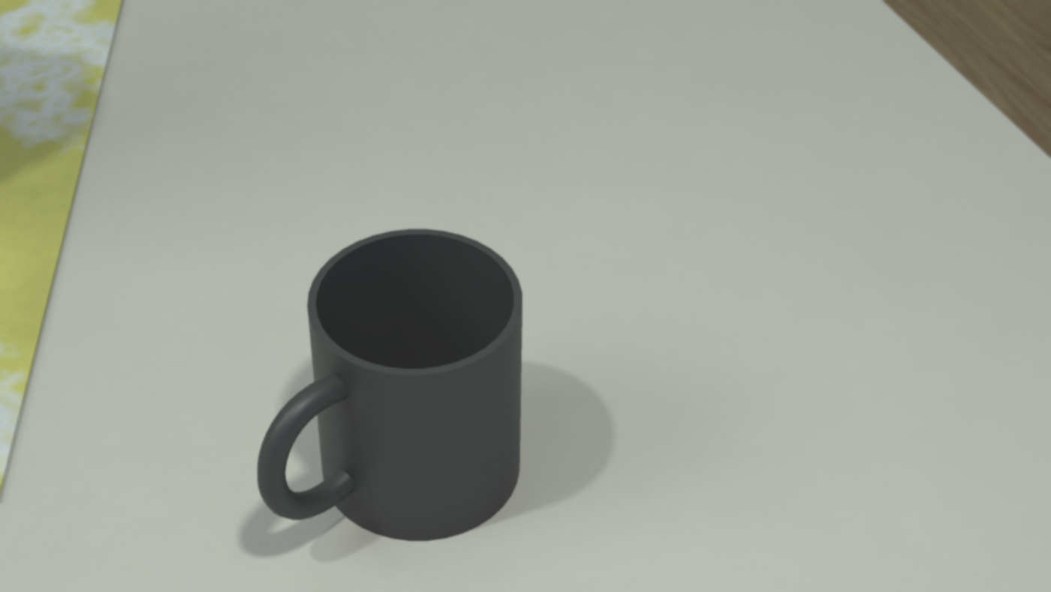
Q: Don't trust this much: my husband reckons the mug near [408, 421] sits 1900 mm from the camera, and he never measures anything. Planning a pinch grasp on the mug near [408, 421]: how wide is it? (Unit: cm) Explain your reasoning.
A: Depth: about 65.8 cm
Opposite edges: (312, 364), (520, 404)
Apparent span = sqrt((520 - 312)^2 + (404 - 364)^2) = 212 px
Focal length: about 1870 px
Real span = depth * apparent span / focal length = 65.8 * 212 / 1870 = 7.5 cm
